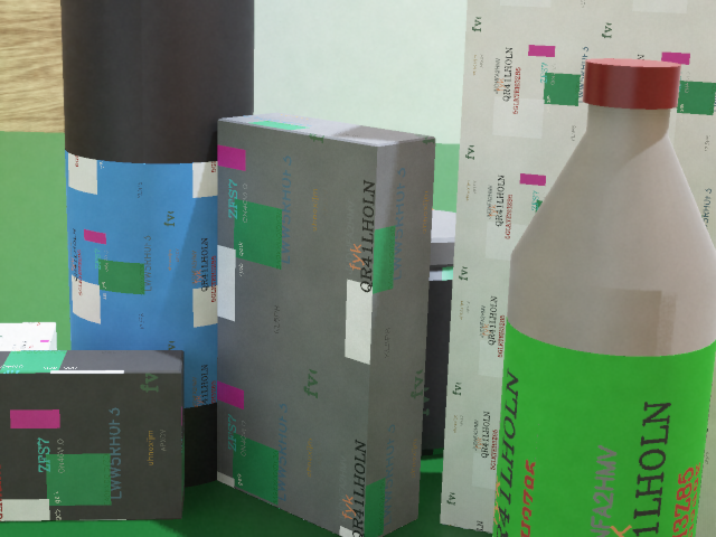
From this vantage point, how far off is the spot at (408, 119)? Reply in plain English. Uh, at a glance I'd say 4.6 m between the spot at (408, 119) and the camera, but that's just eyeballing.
The range from the camera to the spot at (408, 119) is 3.686 m.

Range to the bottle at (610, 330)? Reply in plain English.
In camera coordinates, the bottle at (610, 330) has a depth of 0.373 m.

